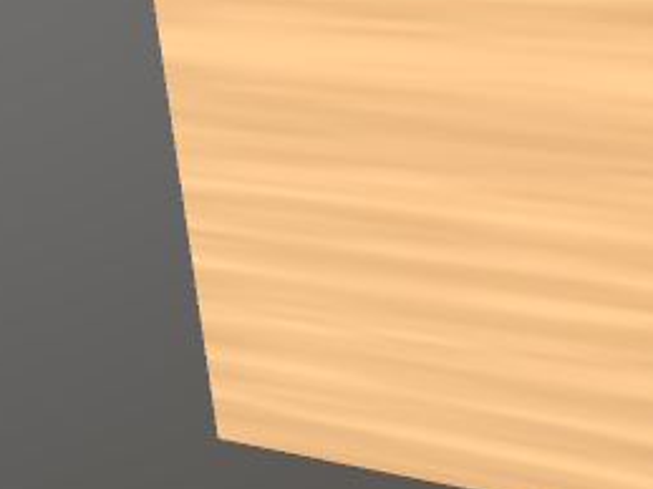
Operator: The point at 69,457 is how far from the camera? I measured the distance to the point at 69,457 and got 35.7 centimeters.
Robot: 35.7 centimeters
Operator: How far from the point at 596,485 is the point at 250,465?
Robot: 7.7 centimeters
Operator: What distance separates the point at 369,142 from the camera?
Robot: 28.2 centimeters
